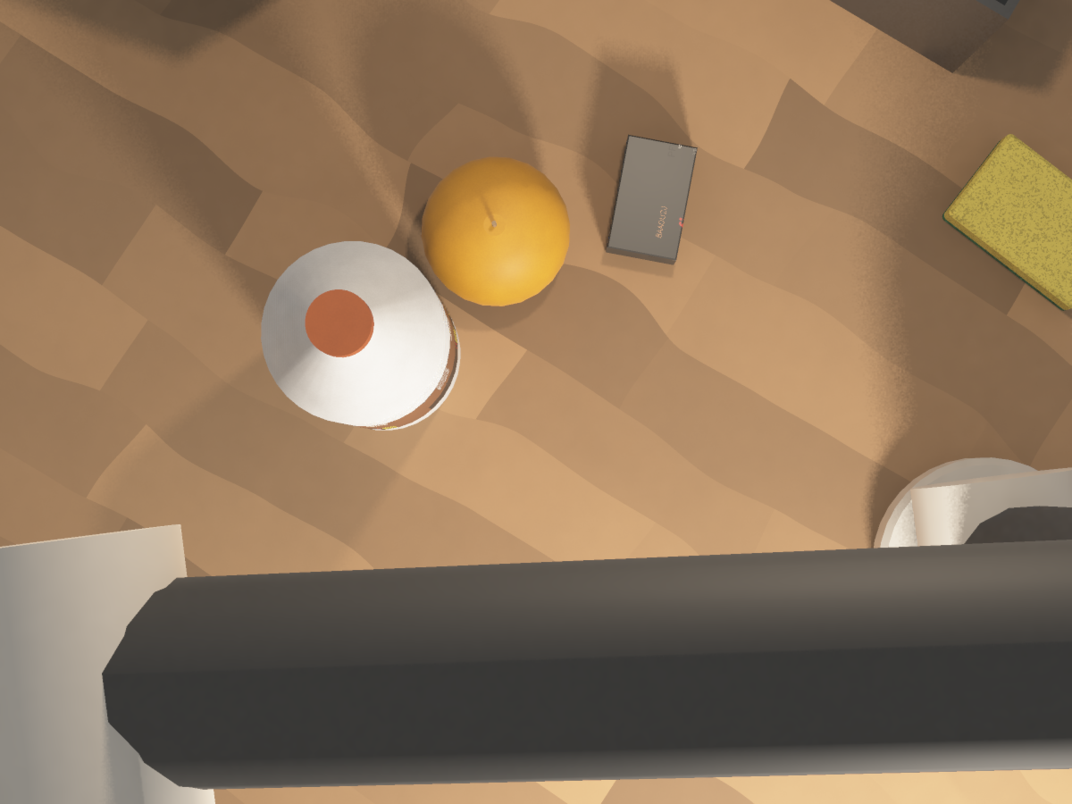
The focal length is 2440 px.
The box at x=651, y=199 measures 40 millimetres across.
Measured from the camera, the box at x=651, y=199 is 1373 millimetres away.
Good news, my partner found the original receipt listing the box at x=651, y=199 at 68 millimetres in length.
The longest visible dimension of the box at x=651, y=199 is 68 millimetres.
